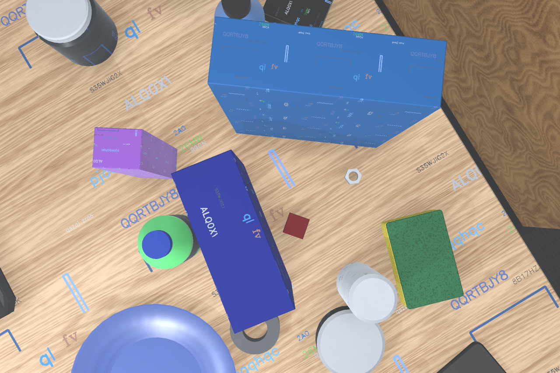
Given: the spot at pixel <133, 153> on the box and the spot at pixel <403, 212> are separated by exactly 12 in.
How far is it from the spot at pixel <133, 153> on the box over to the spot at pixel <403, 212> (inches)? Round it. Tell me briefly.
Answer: Based on your figure, 12 in.
